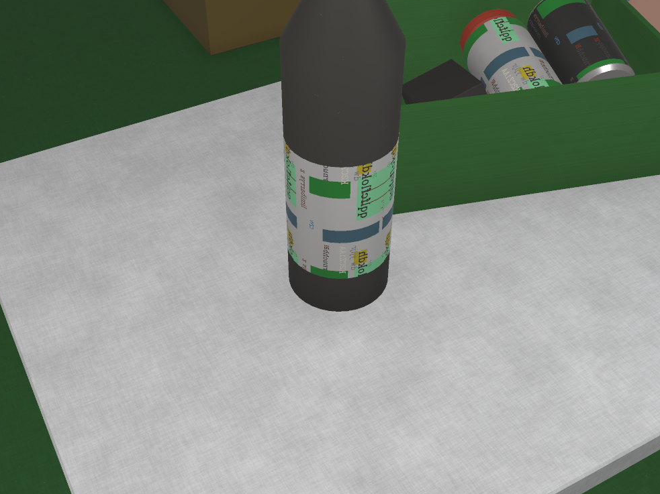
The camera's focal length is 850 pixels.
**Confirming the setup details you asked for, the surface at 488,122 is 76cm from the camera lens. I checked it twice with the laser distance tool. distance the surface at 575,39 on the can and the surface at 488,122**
14.2cm

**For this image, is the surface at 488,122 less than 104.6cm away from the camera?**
yep

